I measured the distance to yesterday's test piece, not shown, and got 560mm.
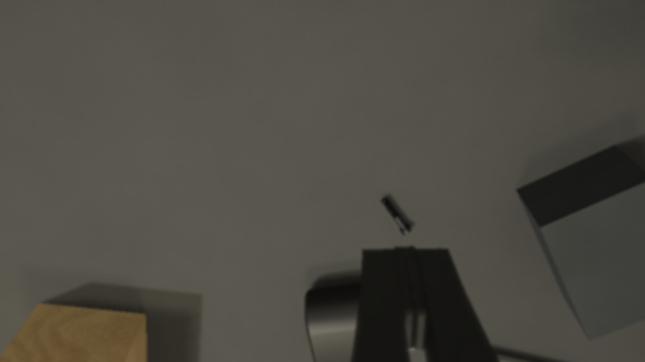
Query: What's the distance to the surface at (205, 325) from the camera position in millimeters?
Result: 255mm.
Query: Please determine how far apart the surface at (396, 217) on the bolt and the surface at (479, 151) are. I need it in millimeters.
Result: 43mm.
